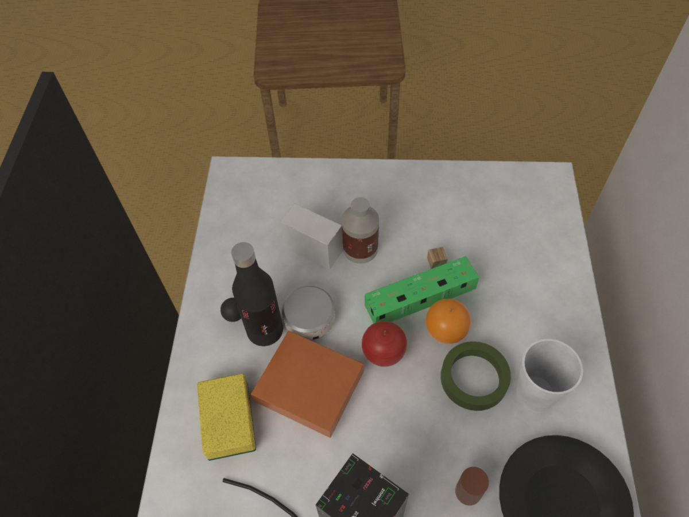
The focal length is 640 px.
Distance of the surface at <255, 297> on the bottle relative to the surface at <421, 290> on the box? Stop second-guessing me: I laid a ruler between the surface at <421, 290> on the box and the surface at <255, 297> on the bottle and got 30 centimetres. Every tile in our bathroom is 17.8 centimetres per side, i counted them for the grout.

30 centimetres

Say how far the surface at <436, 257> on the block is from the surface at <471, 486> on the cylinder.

41.2 centimetres

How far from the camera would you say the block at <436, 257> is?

116.1 centimetres

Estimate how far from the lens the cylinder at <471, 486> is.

90.7 centimetres

